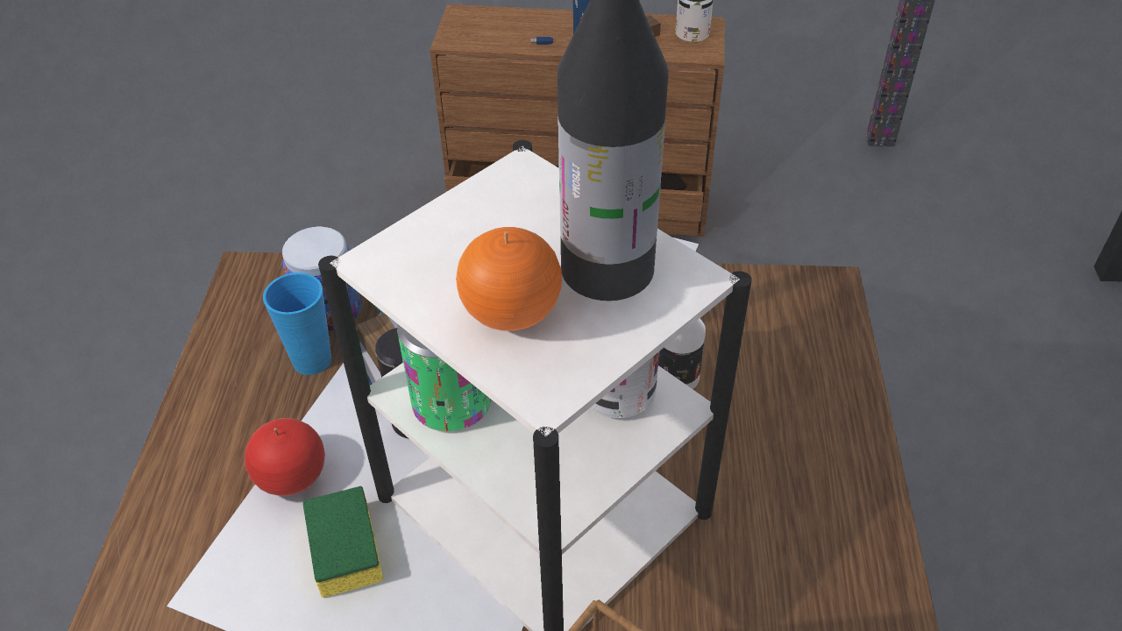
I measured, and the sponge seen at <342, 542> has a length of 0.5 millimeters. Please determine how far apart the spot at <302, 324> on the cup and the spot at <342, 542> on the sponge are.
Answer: Around 260 millimeters.
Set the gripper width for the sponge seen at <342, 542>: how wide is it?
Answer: About 63 millimeters across.
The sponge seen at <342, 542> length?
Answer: 0.5 millimeters can't be right. It looks like about 100 millimeters.
